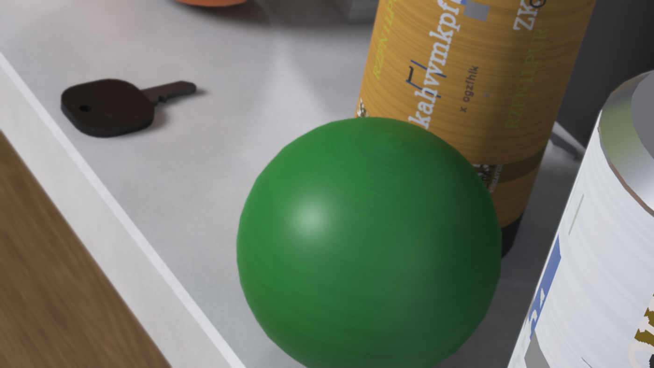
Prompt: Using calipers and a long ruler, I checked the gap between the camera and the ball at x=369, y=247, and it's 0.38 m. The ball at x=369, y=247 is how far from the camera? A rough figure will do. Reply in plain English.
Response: That's given as 0.38 m.

